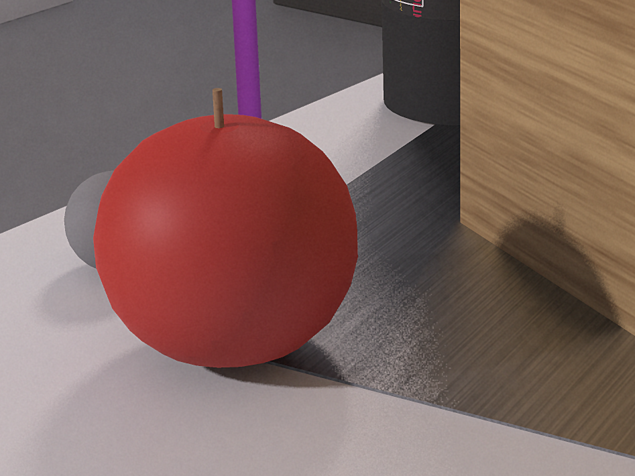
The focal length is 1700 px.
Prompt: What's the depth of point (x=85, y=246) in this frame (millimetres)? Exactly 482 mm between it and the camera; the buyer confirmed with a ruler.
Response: It's 482 mm away.

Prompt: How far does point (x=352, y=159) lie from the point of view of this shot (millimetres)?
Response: The depth is 571 mm.

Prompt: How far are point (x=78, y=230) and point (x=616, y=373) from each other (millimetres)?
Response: Straight line: 157 mm.

